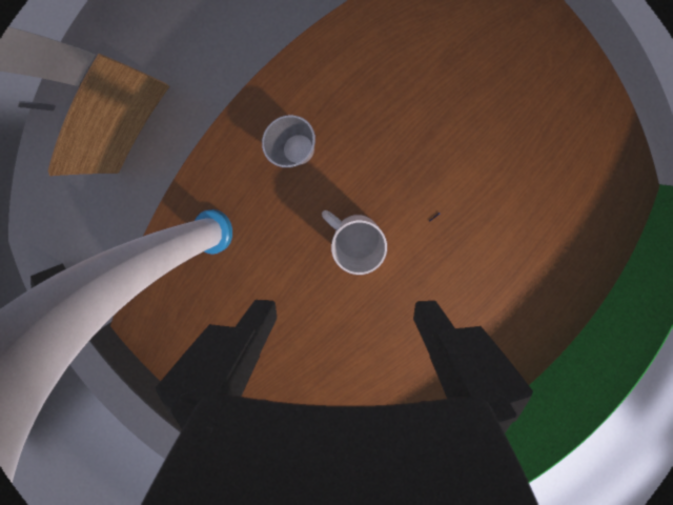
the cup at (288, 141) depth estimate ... 41.9 centimetres
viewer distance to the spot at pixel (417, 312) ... 11.8 centimetres
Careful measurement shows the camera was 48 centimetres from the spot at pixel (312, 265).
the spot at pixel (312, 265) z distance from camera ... 48 centimetres
